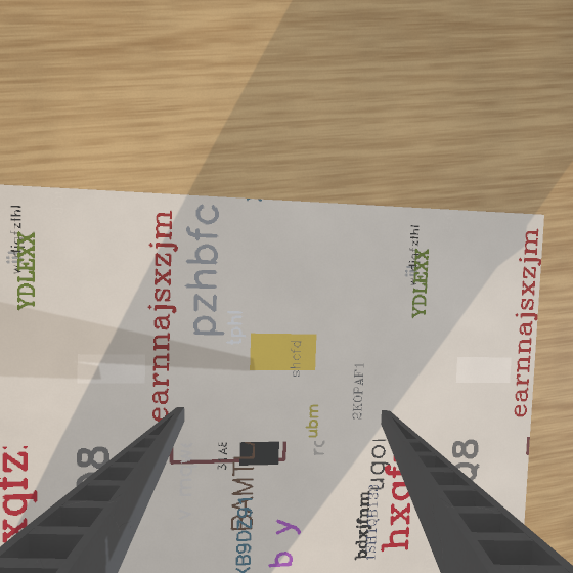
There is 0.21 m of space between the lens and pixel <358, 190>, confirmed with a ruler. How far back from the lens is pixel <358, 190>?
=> According to the information above, 0.21 m.
